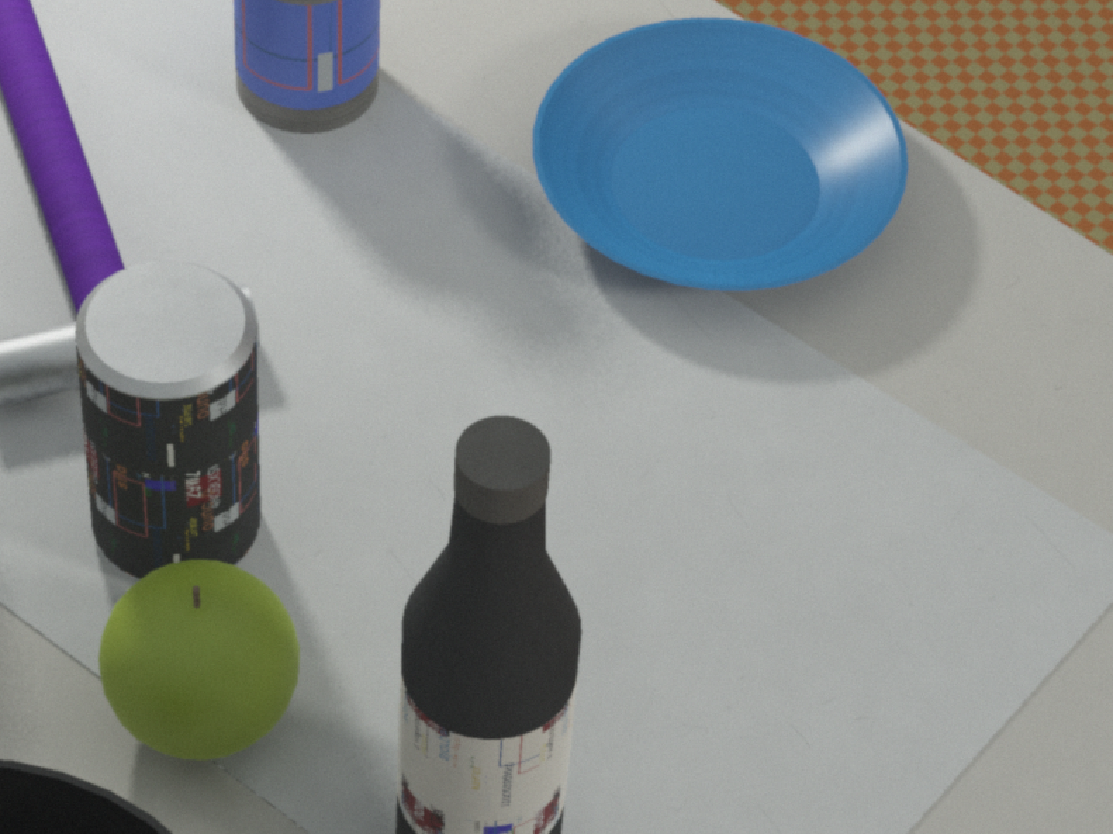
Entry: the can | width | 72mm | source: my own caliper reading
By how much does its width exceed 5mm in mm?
67mm.

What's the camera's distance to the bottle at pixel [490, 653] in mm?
1233mm.

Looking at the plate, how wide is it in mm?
177mm.

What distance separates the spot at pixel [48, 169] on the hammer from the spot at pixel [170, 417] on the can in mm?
253mm.

